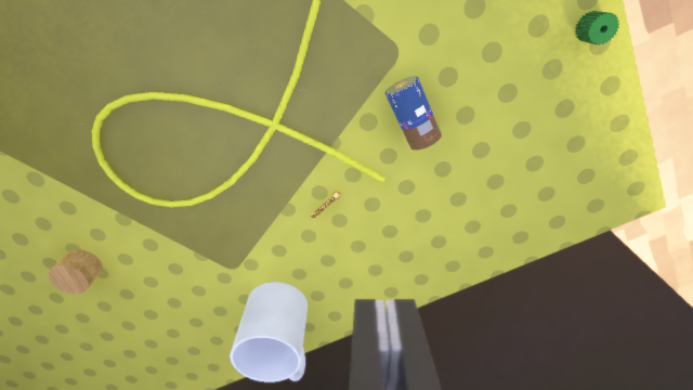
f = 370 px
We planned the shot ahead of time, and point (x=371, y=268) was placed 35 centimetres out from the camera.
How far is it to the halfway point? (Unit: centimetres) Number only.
17.5
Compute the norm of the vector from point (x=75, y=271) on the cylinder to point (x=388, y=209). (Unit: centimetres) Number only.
27.7
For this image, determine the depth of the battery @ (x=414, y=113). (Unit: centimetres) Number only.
25.2
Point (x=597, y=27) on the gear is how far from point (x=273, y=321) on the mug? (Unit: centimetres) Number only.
31.6
